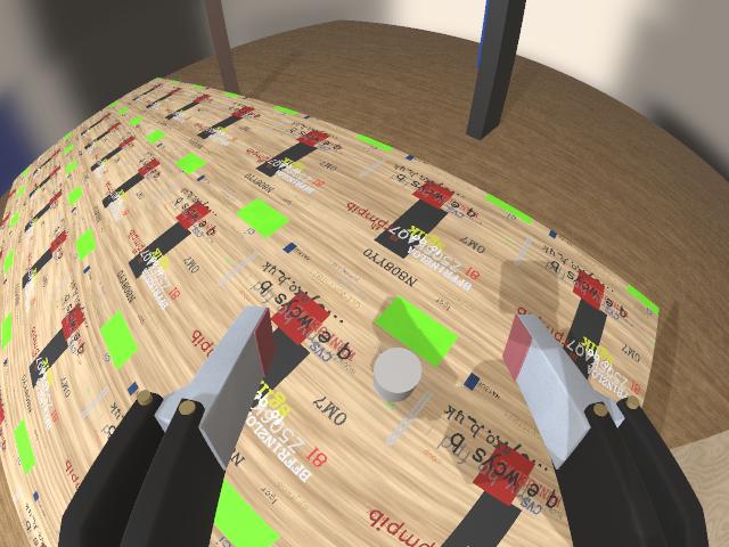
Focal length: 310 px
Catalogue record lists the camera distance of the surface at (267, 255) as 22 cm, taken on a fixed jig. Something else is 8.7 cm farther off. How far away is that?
30.7 cm
